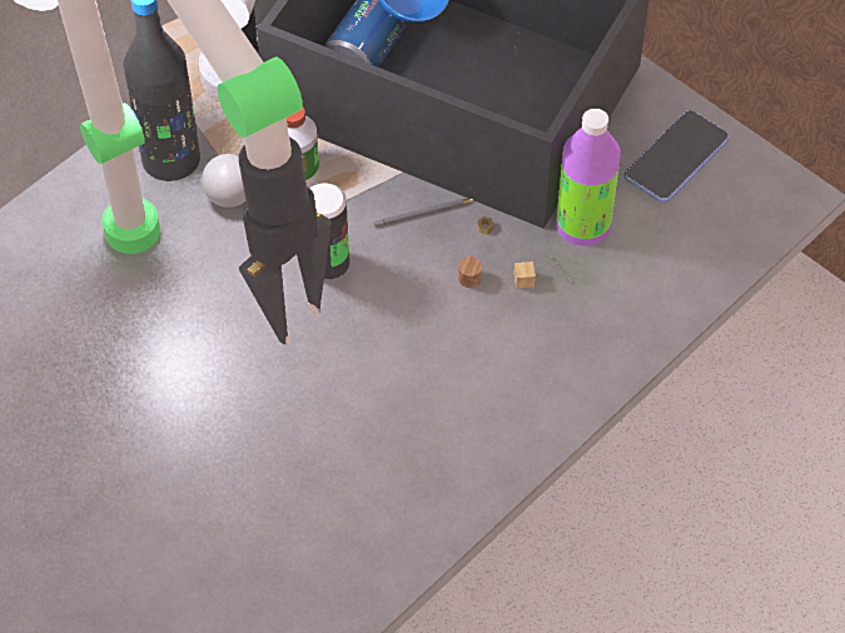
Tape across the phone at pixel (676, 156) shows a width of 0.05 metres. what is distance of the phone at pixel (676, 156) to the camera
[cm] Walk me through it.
True span: about 5.0 cm (from the question)
Edges: (659, 138), (695, 175)
Apparent span = sqrt((695 - 659)^2 + (175 - 138)^2) = 52 px
Focal length: about 2000 px
Depth = focal length * true span / apparent span = 2000 * 5.0 / 52 = 192.3 cm
